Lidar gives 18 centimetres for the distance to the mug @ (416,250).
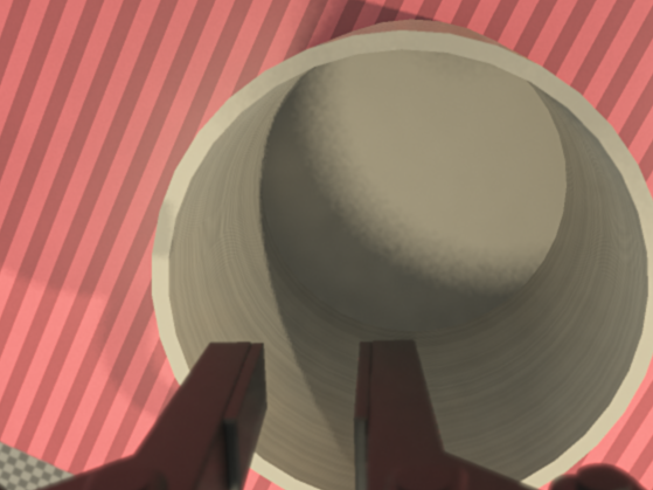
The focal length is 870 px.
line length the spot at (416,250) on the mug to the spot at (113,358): 7 centimetres
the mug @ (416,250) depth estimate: 18 centimetres
